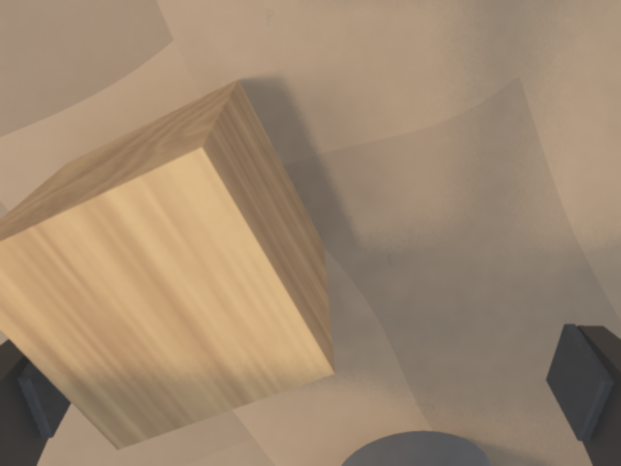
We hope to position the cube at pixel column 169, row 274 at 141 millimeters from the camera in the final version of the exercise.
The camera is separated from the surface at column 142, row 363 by 83 millimeters.
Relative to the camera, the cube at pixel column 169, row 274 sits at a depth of 75 millimeters.
